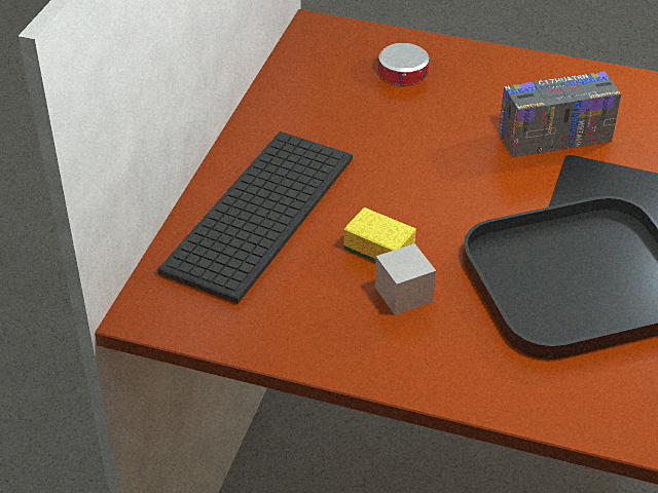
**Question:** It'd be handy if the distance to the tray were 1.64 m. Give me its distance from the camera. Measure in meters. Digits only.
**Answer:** 1.72

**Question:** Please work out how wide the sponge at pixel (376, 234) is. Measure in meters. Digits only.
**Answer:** 0.08

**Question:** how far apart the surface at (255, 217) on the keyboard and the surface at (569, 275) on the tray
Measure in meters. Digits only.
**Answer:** 0.46

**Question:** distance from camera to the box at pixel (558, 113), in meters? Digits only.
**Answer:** 1.89

